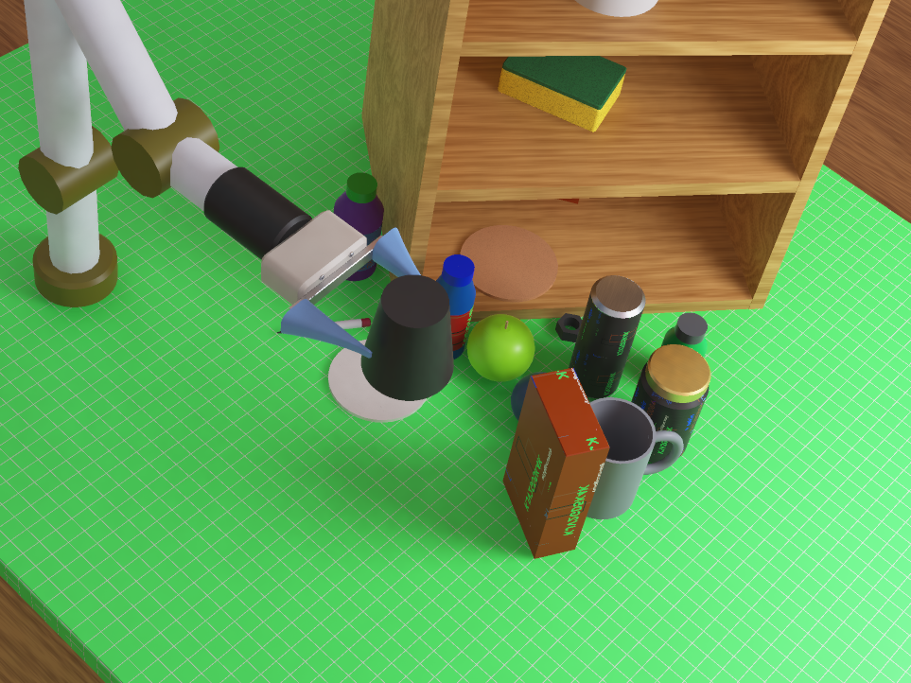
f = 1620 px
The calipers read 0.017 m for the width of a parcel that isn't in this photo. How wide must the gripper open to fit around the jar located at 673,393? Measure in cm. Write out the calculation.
Distance ~ 150.5 cm
Endpoints: (638, 383), (701, 408)
Size in pixels = sqrt((701 - 638)**2 + (408 - 383)**2) = 68 px
True size = distance * size in pixels / focal length = 150.5 * 68 / 1620 = 6.3 cm
